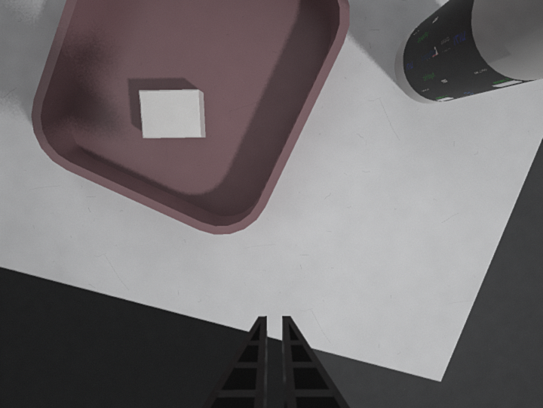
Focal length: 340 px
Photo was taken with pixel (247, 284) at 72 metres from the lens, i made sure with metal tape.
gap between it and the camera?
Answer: I think there's been a mix-up: it looks like 0.252 metres, not 72 metres.
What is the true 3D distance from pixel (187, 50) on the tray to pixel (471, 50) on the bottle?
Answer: Estimated: 0.163 metres.
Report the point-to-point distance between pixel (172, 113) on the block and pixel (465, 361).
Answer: They're about 1.517 metres apart.
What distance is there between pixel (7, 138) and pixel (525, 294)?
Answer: Straight line: 1.566 metres.
